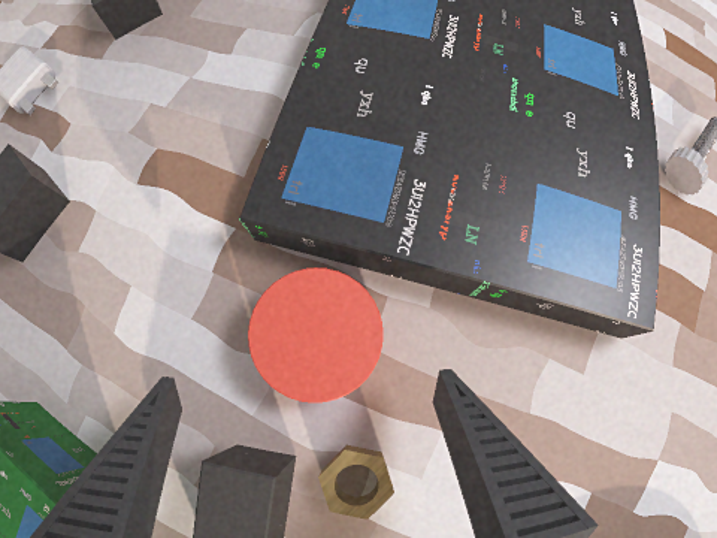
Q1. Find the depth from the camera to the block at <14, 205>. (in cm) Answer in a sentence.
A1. The camera sees the block at <14, 205> at a depth of 16.4cm.

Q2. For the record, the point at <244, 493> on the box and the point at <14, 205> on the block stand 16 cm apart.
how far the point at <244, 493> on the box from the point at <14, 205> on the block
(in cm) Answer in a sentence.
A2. The straight-line distance between the point at <244, 493> on the box and the point at <14, 205> on the block is 16cm.

